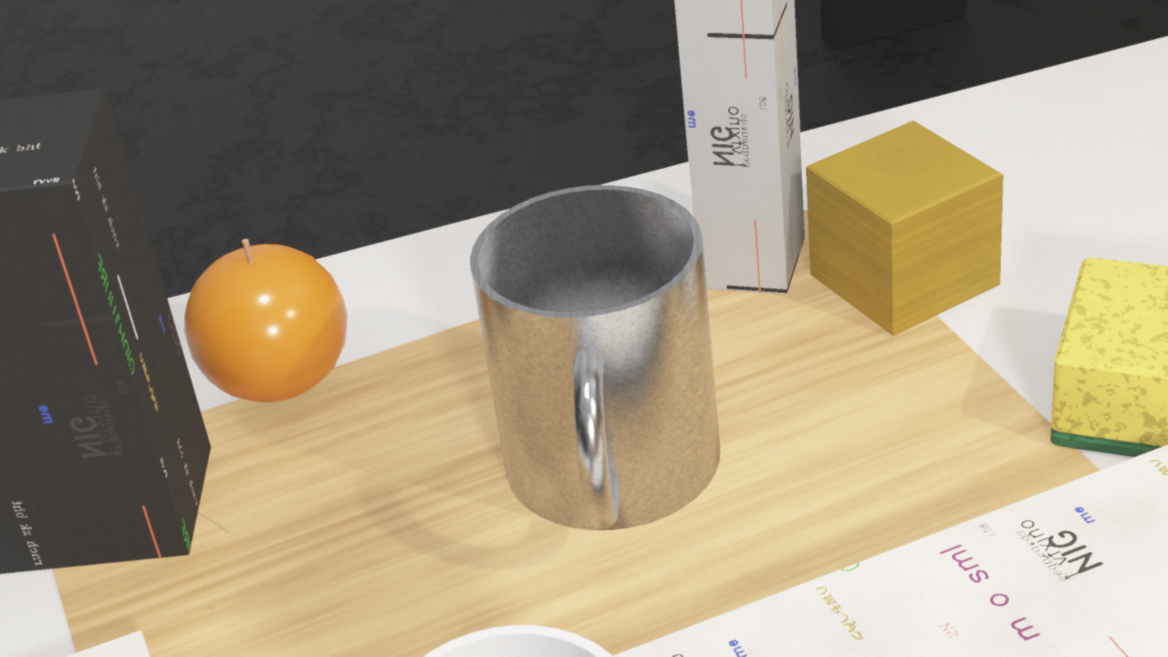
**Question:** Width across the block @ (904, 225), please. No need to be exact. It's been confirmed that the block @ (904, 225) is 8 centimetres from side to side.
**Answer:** 8 centimetres.

